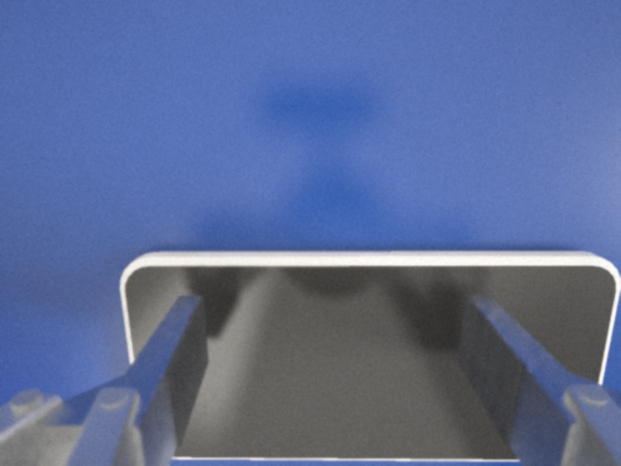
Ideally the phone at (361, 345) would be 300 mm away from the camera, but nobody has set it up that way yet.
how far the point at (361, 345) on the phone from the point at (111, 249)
roughly 82 mm
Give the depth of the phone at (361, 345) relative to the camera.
roughly 133 mm
